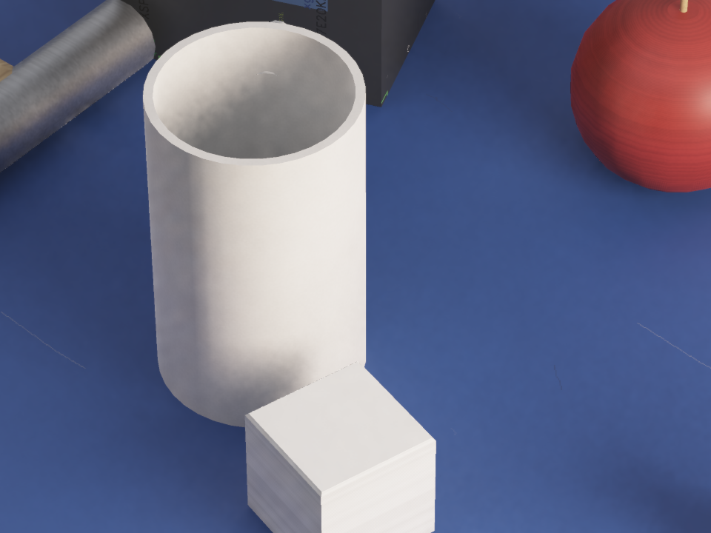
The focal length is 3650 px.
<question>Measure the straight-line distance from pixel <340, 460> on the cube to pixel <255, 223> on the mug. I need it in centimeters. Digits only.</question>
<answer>7.6</answer>
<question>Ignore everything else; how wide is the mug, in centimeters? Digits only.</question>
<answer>6.7</answer>
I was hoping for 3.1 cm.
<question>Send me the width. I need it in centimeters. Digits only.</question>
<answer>6.7</answer>
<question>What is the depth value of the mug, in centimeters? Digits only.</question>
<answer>110.2</answer>
